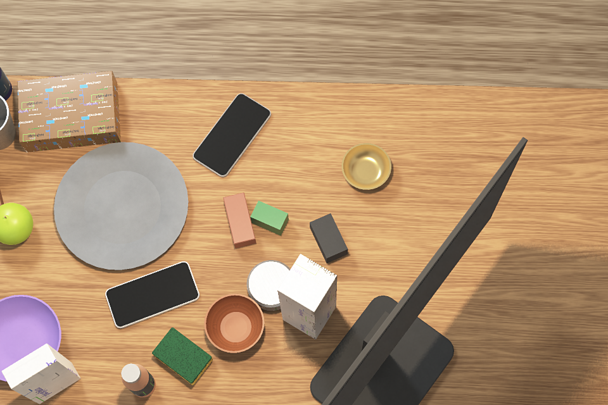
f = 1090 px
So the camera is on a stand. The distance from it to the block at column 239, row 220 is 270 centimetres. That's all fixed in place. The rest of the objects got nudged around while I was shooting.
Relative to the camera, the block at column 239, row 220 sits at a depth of 270 centimetres.
